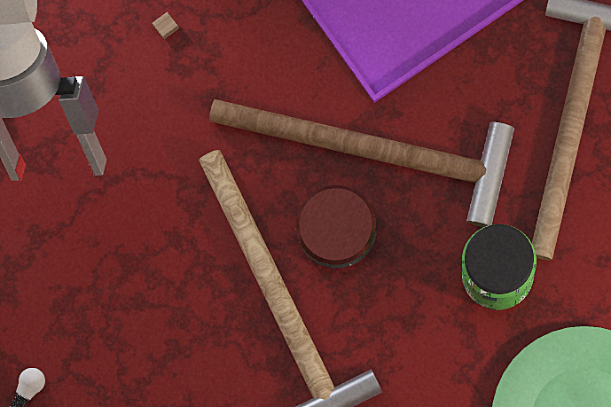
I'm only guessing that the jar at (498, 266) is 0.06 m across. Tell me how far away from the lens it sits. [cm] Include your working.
True size ≈ 7.4 cm
Endpoints: (462, 266), (535, 266)
Apparent size = 535 - 462 = 73 px
Focal length ≈ 2450 px
Distance from the camera = focal length · true size / apparent size = 2450 · 7.4 / 73 = 248.4 cm
